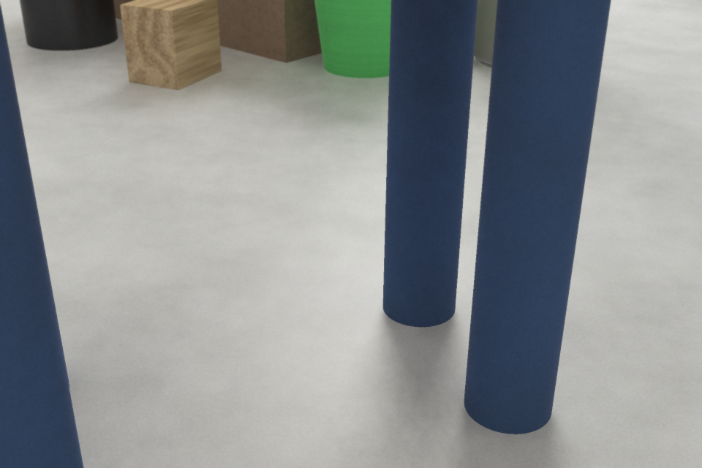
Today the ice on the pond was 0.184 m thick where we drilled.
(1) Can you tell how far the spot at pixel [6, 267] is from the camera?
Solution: 0.174 m
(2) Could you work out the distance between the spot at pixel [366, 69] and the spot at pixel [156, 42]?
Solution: 0.146 m
